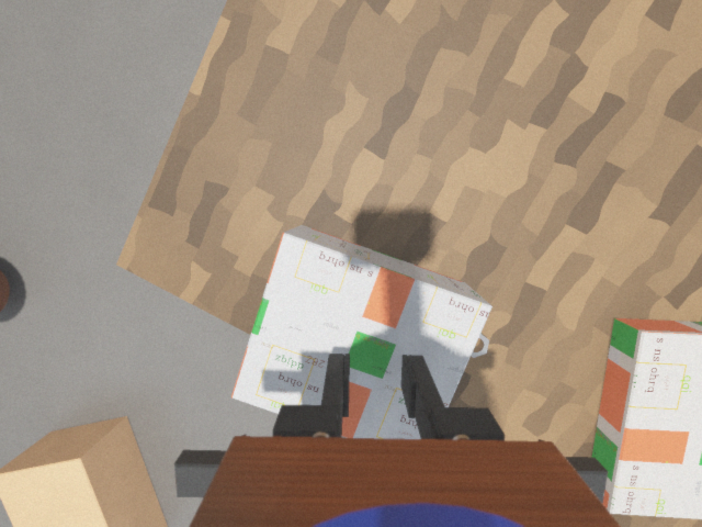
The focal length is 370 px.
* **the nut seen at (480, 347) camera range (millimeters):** 200
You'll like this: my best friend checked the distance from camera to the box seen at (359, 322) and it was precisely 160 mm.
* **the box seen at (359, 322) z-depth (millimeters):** 160
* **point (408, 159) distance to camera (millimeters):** 192
